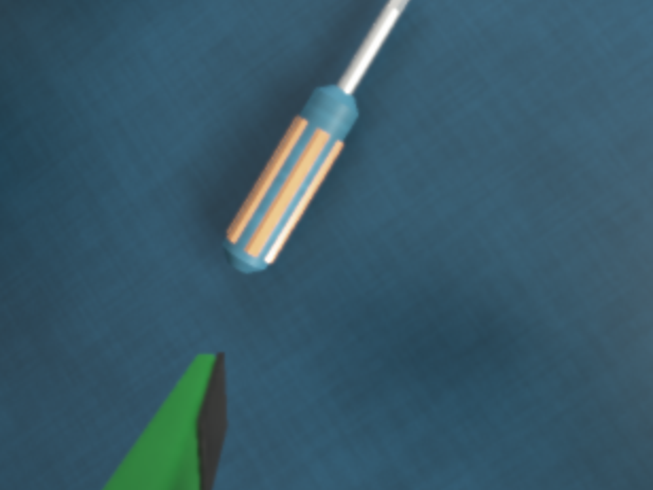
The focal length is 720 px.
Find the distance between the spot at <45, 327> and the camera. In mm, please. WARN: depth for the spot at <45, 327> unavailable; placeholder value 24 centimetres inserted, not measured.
approximately 178 mm

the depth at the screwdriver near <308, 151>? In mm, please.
approximately 153 mm

